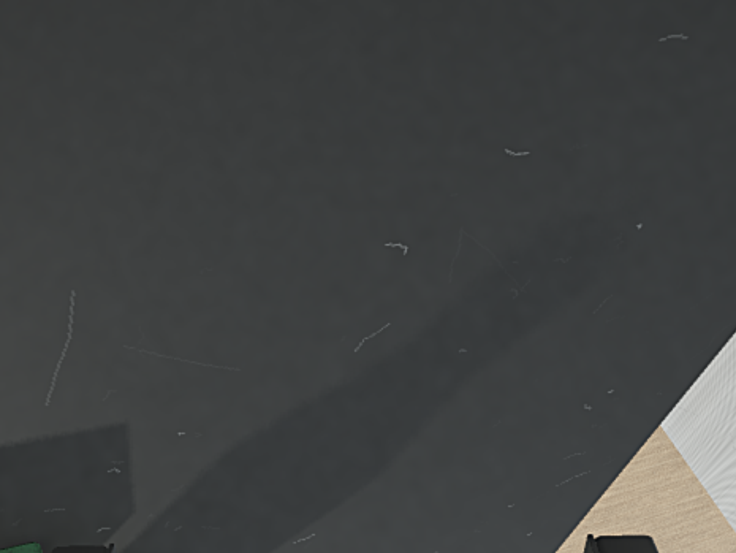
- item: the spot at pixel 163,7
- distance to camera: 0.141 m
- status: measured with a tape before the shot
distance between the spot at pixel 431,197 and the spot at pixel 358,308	0.045 m.
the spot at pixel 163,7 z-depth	0.141 m.
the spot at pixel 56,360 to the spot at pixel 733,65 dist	0.203 m.
